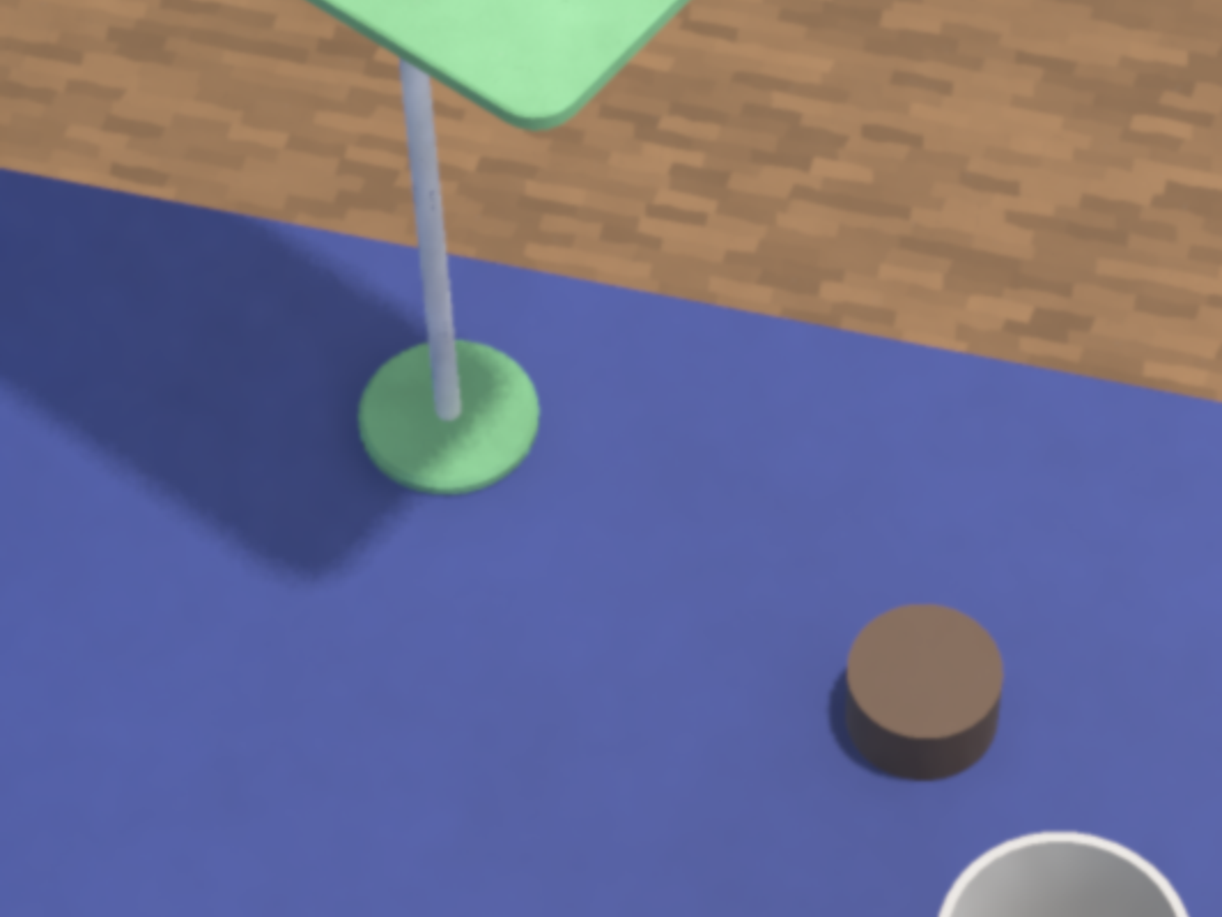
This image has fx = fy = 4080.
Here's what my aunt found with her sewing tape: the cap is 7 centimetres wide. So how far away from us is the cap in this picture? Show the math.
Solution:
True size = 7.0 cm (as stated)
Edge pixels: (846, 692), (1000, 692)
Apparent size = 1000 - 846 = 154 px
Depth = focal length * true size / apparent size = 4080 * 7.0 / 154 = 185.5 cm
